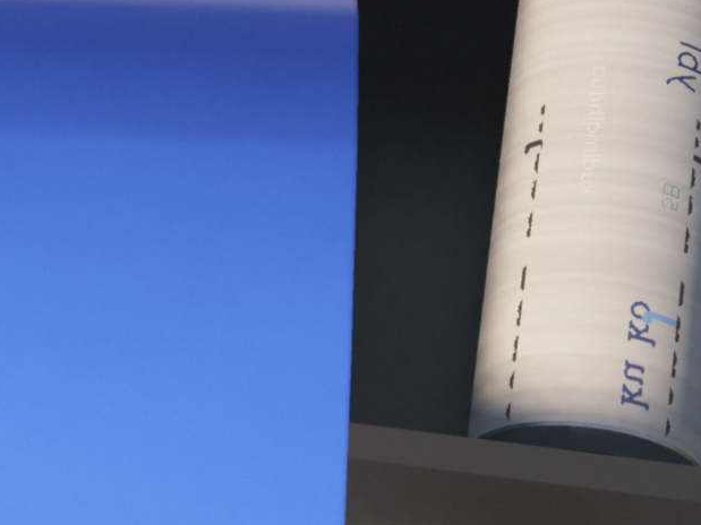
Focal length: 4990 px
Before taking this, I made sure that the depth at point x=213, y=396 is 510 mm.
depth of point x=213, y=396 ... 510 mm
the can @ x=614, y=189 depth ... 1108 mm
